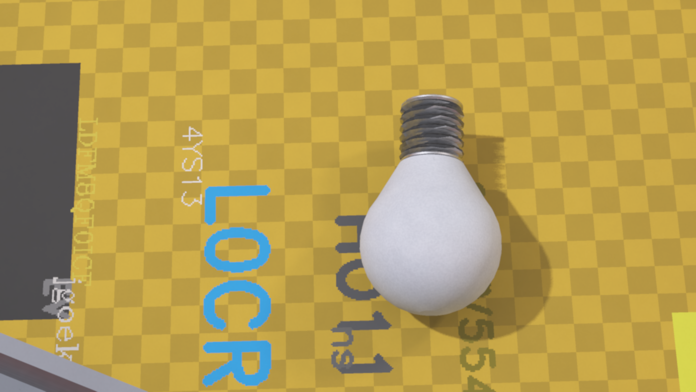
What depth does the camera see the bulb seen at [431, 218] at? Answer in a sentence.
I'd estimate 0.485 m.
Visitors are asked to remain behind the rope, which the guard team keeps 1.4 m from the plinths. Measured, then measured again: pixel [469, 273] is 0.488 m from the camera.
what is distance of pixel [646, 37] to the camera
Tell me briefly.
0.568 m from the camera.
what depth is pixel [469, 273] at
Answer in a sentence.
The stated value is 0.488 m.
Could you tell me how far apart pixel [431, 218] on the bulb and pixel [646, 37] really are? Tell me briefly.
Straight line: 0.15 m.
